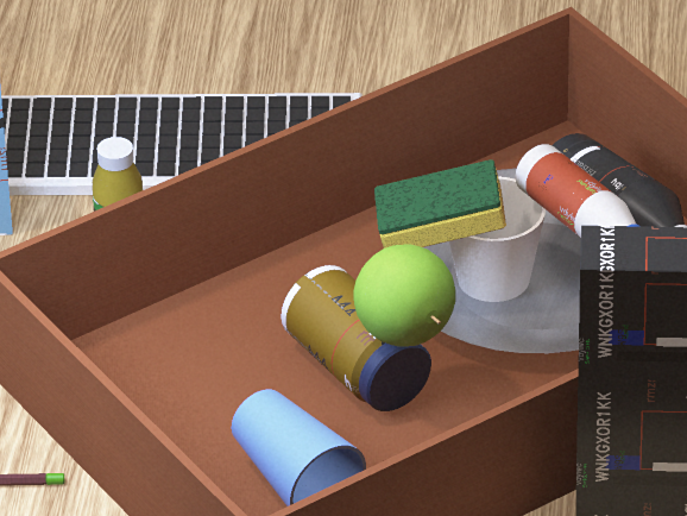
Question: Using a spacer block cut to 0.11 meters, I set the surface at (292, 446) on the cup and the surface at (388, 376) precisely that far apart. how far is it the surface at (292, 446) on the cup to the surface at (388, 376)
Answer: 0.11 meters

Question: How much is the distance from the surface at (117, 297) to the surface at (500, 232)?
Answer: 0.27 meters

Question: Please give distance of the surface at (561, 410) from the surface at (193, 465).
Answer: 0.25 meters

